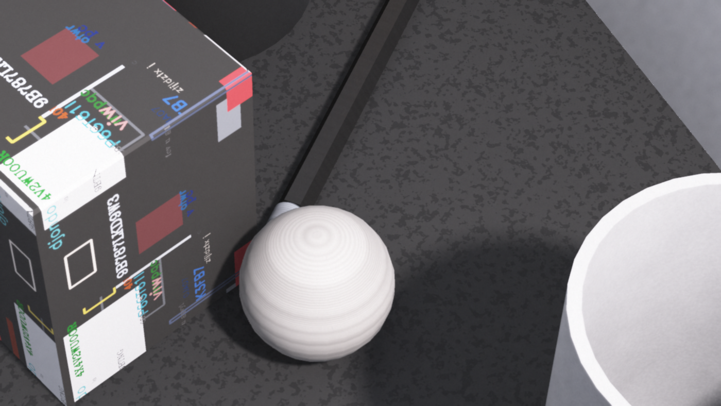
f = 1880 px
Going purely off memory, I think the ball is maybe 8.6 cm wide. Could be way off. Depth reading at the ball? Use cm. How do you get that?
True size ≈ 3.9 cm
Opposite edges: (262, 228), (371, 338)
Size in pixels = sqrt((371 - 262)^2 + (338 - 228)^2) = 155 px
Distance from the camera = focal length * true size / size in pixels = 1880 * 3.9 / 155 = 47.3 cm
